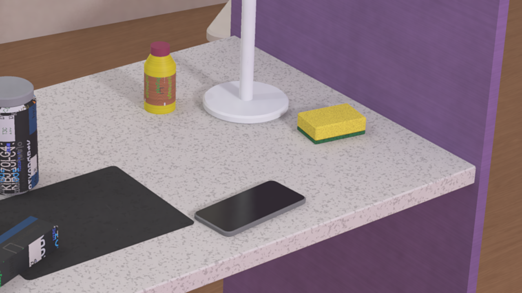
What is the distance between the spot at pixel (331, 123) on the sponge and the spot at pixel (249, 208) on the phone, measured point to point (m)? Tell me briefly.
Roughly 0.26 metres in a straight line.
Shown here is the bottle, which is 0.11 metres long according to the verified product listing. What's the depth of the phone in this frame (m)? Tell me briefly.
Depth: 2.12 metres.
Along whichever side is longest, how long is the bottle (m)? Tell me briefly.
0.11 metres end to end.
